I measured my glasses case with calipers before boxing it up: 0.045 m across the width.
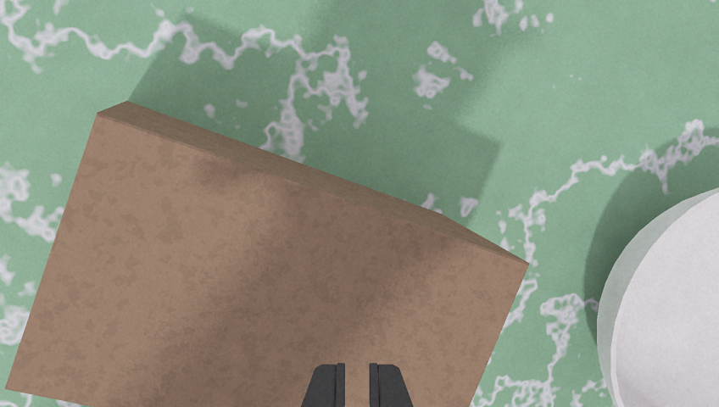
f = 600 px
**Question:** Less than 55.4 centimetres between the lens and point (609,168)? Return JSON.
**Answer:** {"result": true}

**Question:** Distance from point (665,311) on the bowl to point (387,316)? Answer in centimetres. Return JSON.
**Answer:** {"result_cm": 22.8}

